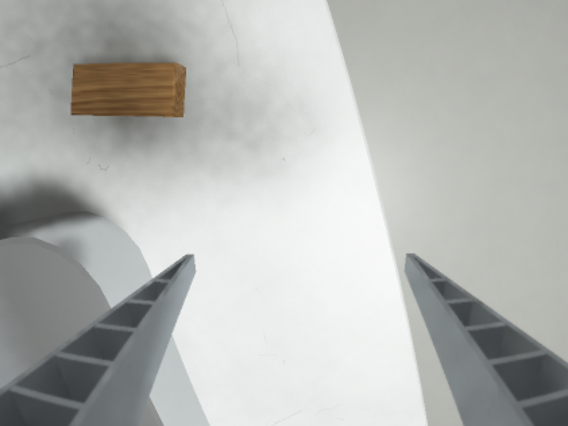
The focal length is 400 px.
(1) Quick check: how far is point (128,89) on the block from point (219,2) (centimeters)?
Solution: Roughly 7.6 cm.
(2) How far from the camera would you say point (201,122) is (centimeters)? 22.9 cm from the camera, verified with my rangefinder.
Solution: Depth: 22.9 cm.
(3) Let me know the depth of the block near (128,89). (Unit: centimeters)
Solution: That's 20 cm.
